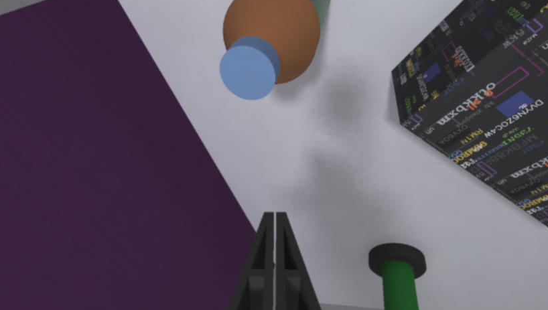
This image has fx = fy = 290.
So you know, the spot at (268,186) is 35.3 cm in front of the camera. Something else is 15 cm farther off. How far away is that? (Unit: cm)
50.3
